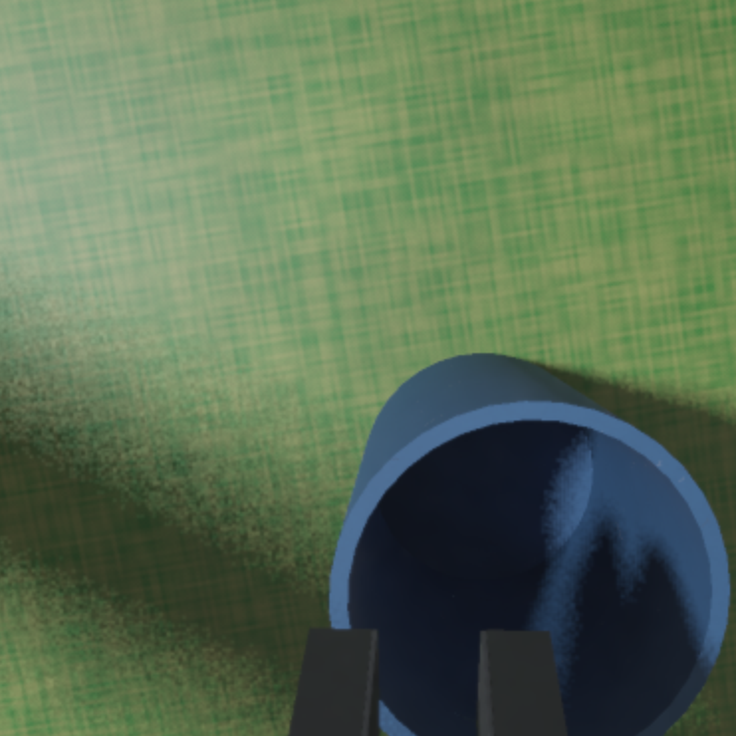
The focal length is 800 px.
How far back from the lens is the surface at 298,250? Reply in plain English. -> In camera coordinates, the surface at 298,250 has a depth of 0.221 m.
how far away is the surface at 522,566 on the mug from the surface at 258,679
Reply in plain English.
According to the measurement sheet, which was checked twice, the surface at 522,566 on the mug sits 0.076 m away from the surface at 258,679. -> The vector from the surface at 522,566 on the mug to the surface at 258,679 has a length of 0.076 m.
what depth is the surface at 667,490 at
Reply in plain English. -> The depth of the surface at 667,490 is 0.128 m.
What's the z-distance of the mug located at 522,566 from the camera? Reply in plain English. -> The distance from the camera to the mug located at 522,566 is 0.203 m.
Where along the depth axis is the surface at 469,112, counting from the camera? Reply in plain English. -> The depth at the surface at 469,112 is 0.196 m.
